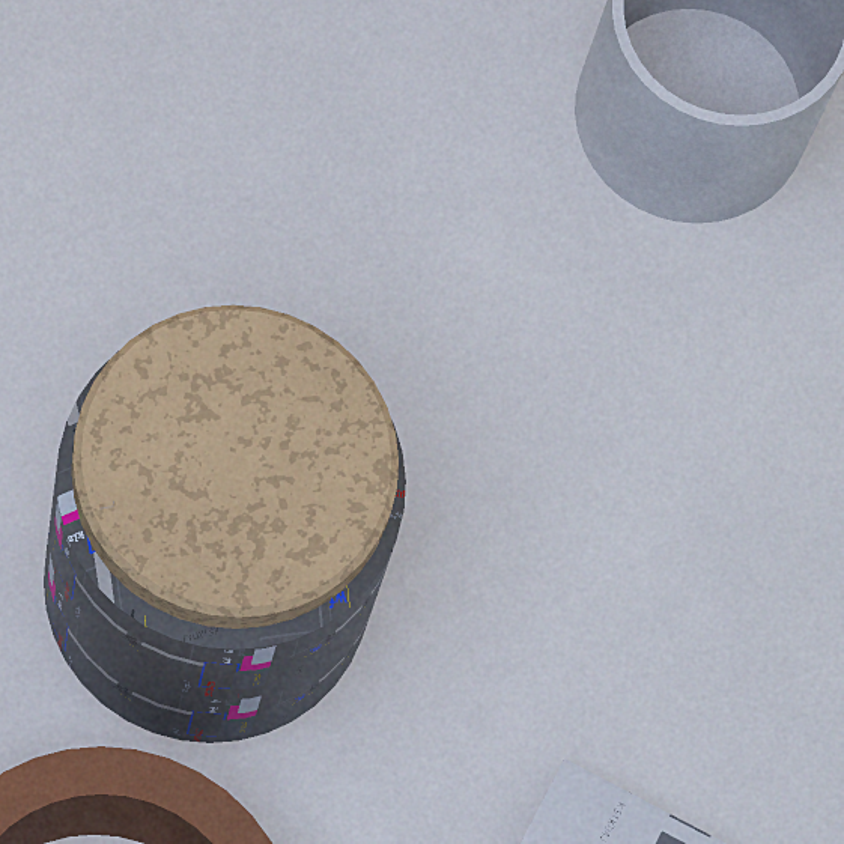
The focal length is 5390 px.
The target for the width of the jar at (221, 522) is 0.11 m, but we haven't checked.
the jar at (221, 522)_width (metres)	0.09
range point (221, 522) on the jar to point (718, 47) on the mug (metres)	0.26
